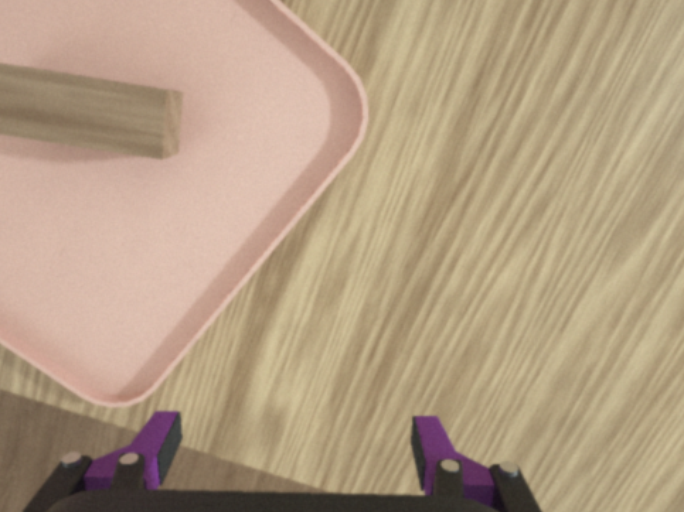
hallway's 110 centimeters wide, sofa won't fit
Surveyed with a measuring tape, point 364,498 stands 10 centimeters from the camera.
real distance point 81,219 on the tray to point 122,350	7 centimeters.
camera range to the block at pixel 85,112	24 centimeters.
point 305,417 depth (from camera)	32 centimeters.
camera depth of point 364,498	10 centimeters.
